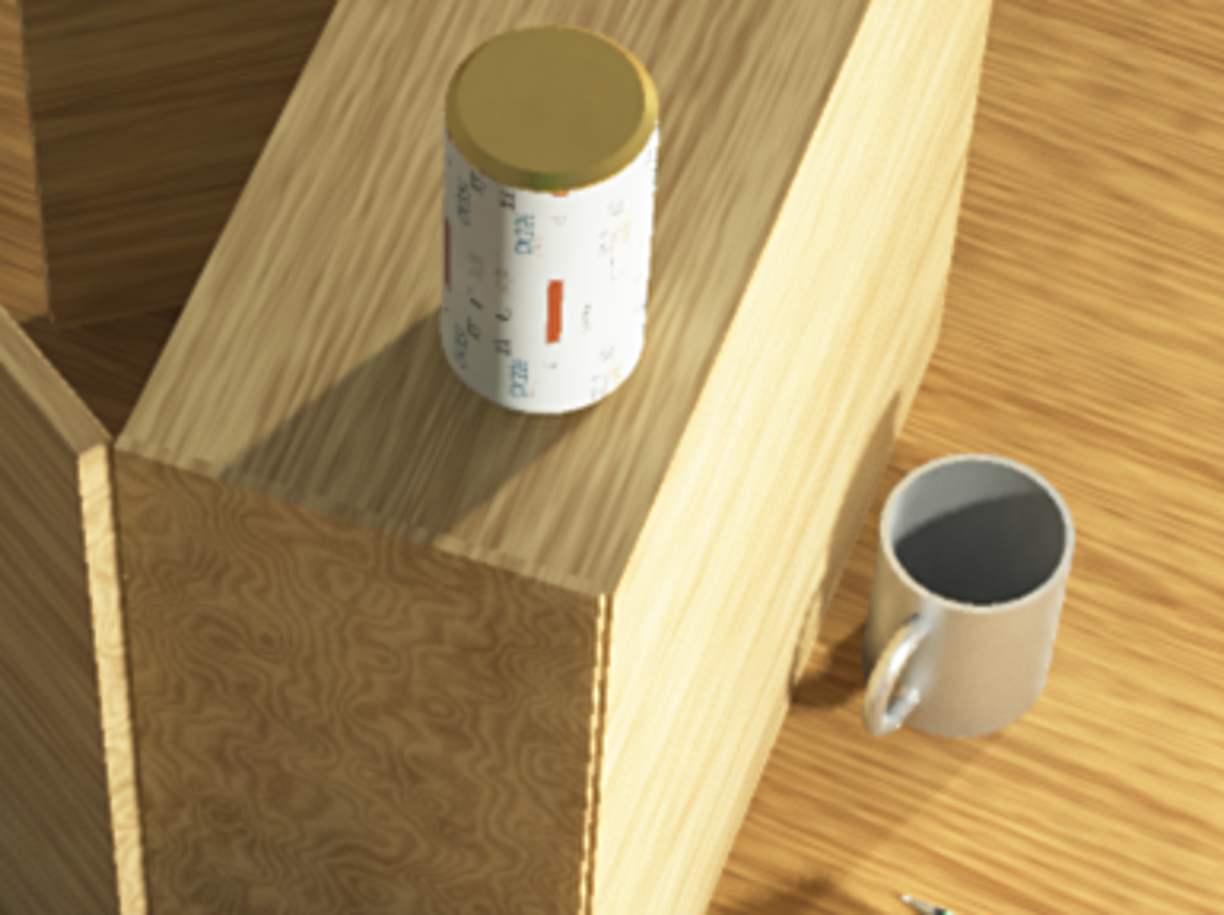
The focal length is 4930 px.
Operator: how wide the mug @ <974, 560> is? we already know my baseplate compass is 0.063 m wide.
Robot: 0.08 m.
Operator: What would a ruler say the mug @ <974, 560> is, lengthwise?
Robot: 0.12 m.
